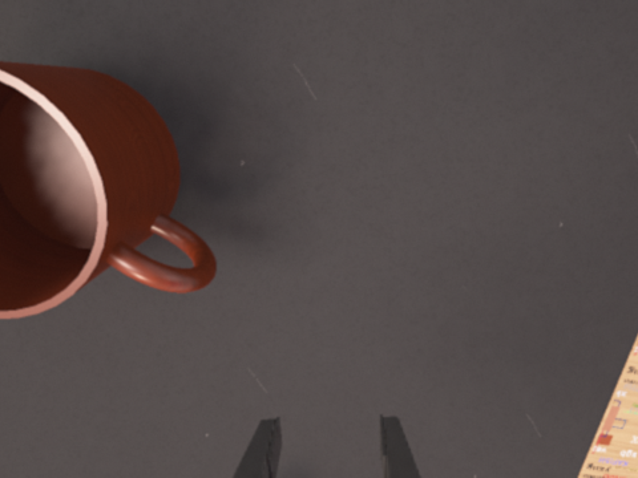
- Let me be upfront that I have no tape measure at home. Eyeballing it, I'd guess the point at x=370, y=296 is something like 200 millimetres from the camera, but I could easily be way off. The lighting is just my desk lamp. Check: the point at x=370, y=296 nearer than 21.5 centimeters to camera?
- no
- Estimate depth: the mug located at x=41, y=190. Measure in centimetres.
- The depth is 24.5 centimeters.
